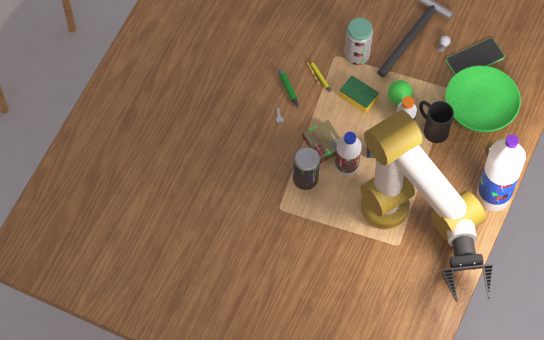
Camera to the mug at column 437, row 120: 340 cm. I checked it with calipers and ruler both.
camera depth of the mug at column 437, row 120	340 cm
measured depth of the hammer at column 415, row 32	349 cm
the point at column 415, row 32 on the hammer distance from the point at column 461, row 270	66 cm
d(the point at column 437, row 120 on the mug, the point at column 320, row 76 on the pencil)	30 cm
